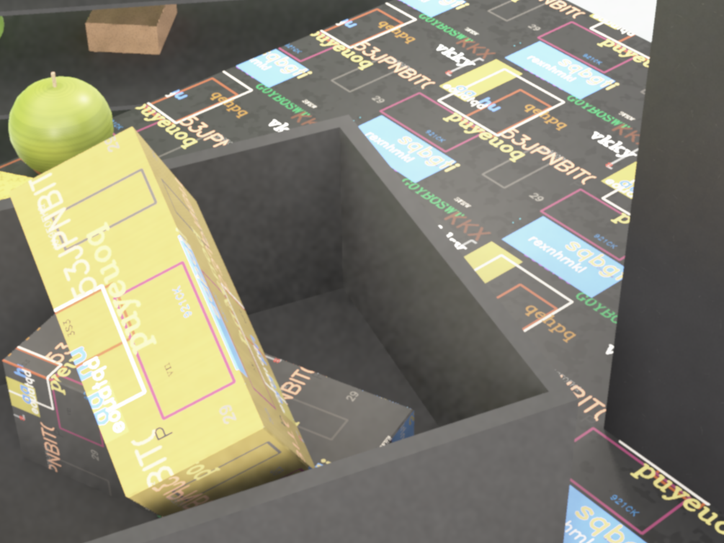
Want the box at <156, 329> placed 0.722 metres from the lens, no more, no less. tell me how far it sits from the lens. 0.658 metres
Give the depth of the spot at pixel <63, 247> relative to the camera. 0.683 metres
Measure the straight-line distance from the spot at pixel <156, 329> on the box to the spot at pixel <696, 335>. 0.268 metres
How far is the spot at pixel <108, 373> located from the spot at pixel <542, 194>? 0.433 metres
